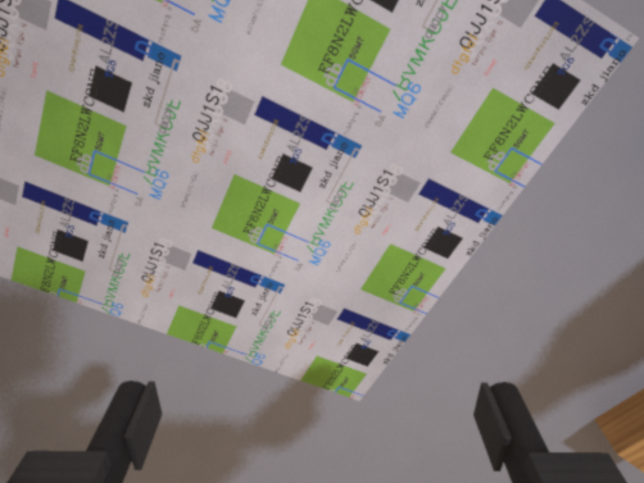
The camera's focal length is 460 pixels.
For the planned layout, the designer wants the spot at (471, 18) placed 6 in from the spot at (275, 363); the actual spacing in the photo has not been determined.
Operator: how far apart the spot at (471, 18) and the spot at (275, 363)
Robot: approx. 7.2 in
